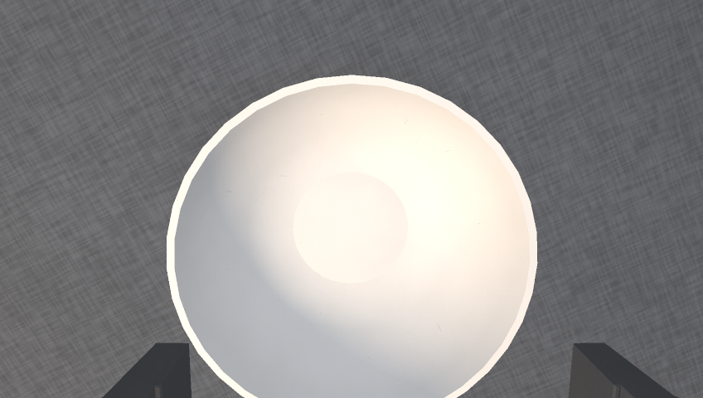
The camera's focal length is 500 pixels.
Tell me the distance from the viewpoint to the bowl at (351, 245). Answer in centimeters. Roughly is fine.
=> about 25 cm
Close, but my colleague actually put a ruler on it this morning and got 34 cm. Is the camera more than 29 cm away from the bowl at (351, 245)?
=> yep
